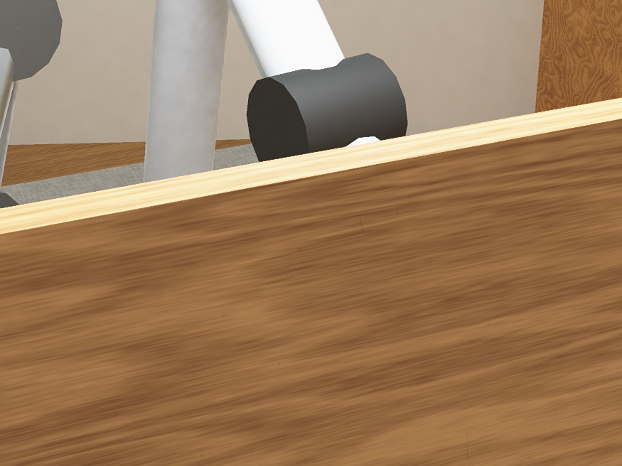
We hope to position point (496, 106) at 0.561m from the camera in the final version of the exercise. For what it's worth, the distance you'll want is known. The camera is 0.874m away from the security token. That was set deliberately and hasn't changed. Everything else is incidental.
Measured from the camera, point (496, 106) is 3.636m away.
